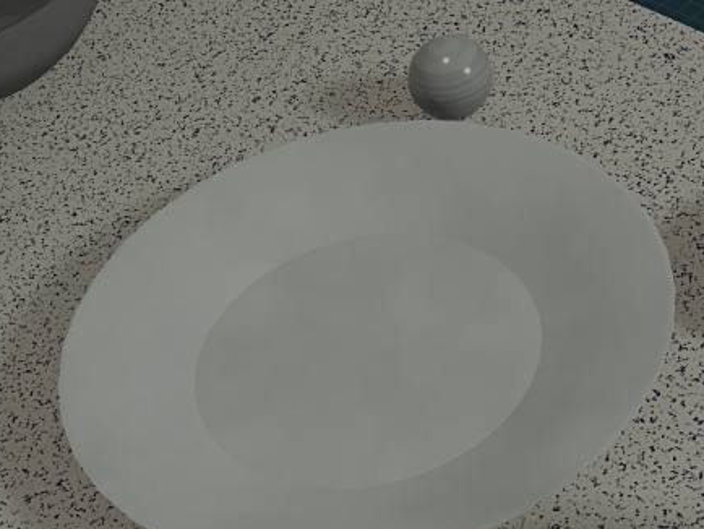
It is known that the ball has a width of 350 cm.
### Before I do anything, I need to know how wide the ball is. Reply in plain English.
Roughly 3.8 cm. The 350 cm figure must have the wrong number or unit.

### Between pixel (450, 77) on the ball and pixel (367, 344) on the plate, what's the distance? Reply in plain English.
They're about 14.7 cm apart.

